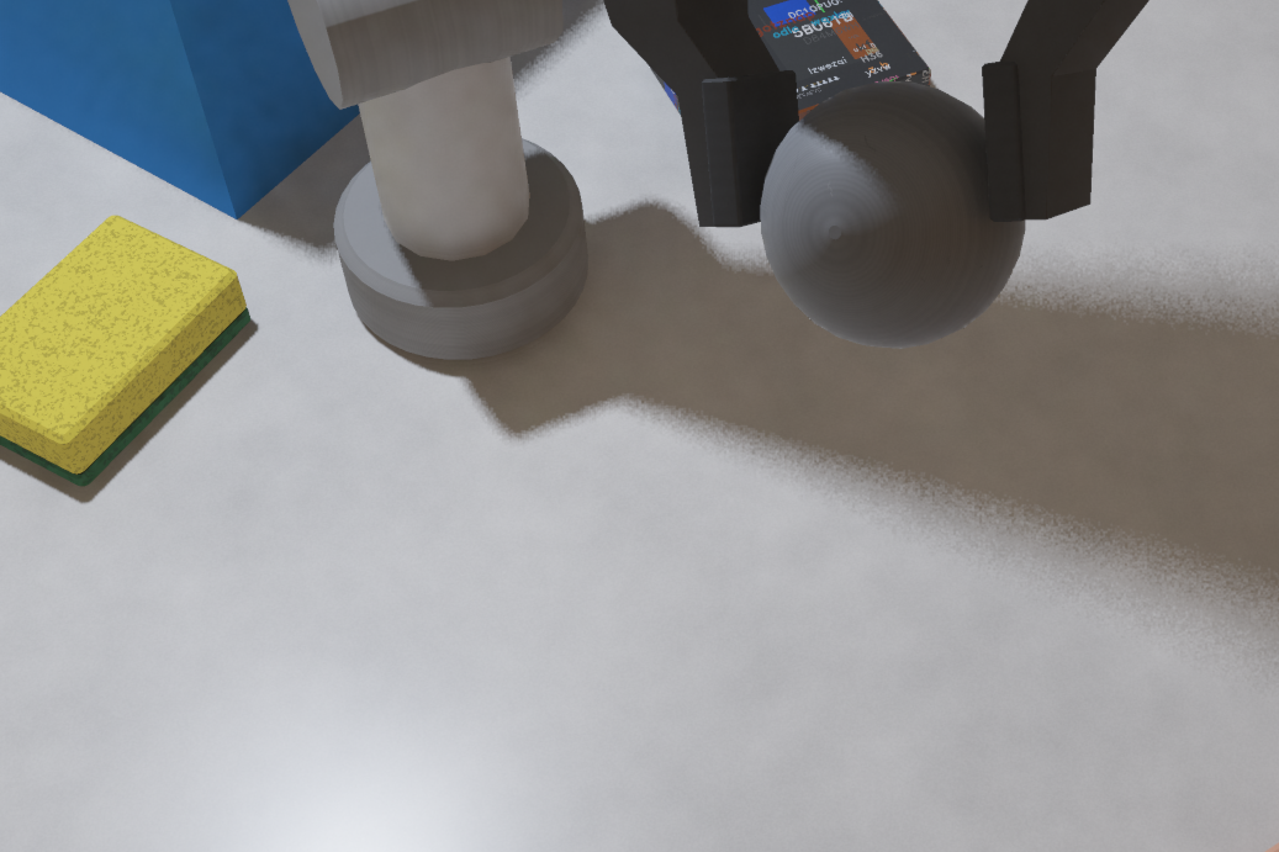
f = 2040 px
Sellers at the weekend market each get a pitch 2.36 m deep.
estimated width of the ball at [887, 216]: 0.037 m
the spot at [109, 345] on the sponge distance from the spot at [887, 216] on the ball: 0.443 m
